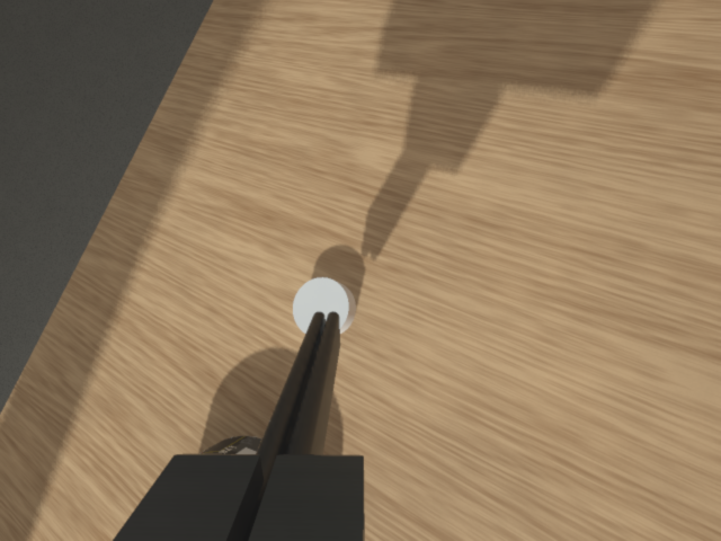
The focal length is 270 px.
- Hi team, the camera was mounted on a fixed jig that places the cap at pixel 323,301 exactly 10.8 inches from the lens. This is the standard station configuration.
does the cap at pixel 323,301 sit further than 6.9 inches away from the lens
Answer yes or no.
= Yes.
